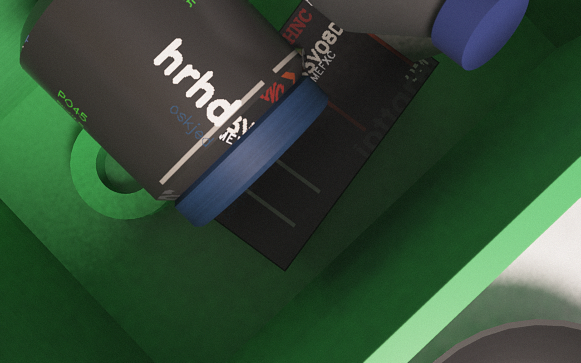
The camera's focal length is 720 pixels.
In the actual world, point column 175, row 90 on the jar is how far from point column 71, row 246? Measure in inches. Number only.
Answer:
7.4
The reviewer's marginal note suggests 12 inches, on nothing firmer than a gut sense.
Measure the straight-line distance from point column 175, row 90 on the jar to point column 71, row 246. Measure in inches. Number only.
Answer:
7.4
